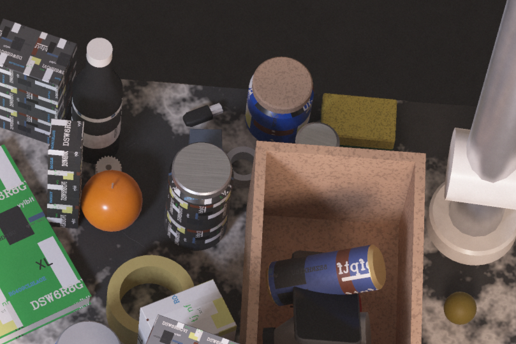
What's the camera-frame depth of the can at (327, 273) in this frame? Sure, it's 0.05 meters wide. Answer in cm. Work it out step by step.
True size: about 5.0 cm (given)
Edge pixels: (321, 253), (328, 293)
Size in the image = sqrt((328 - 321)^2 + (293 - 253)^2) = 41 px
Focal length: about 2950 px
Depth = focal length * true size / size in the image = 2950 * 5.0 / 41 = 359.8 cm
